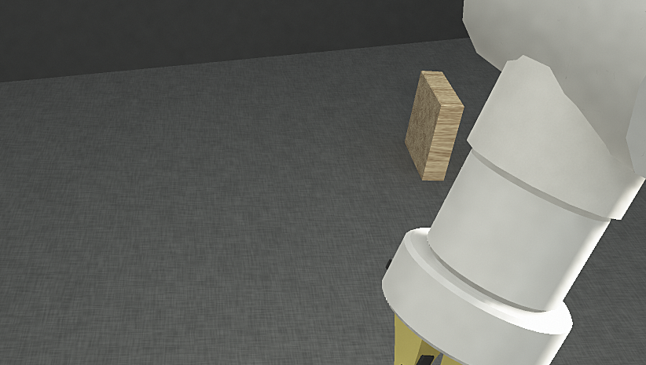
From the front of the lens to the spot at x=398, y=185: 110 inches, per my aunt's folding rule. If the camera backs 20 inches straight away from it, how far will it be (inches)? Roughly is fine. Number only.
130
